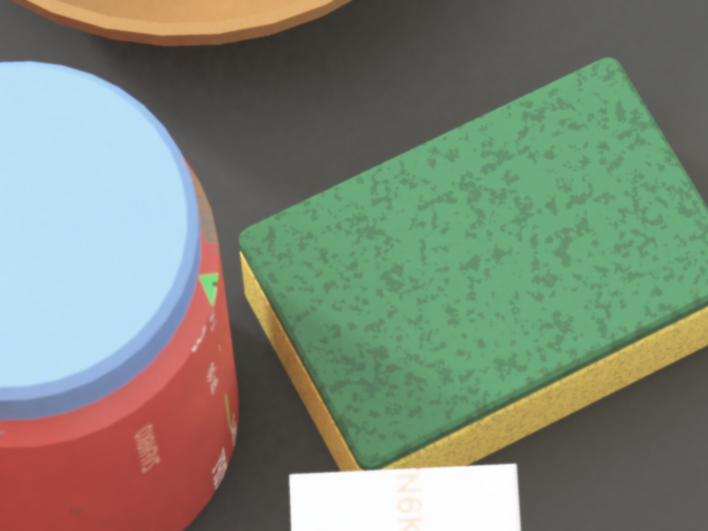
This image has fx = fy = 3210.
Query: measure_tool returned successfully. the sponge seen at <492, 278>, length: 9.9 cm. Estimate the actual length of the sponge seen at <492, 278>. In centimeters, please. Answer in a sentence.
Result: It's 9.9 cm long.
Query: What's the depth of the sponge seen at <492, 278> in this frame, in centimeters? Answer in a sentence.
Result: The depth is 70 cm.
